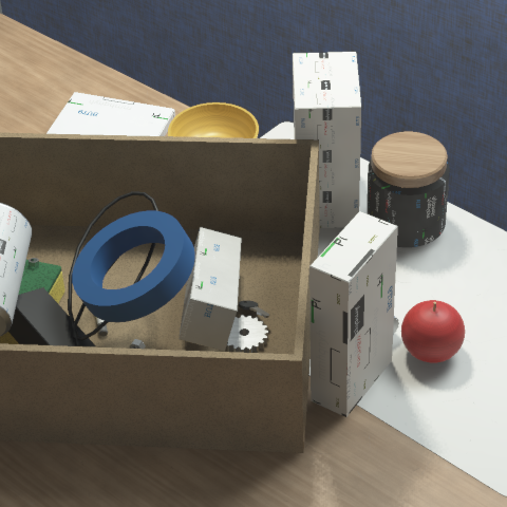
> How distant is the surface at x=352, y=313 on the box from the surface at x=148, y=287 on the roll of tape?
0.18 m
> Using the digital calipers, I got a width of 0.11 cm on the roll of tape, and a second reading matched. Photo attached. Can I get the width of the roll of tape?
I think there's been a mix-up: it looks like 0.11 m, not 0.11 cm.
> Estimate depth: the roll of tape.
1.3 m
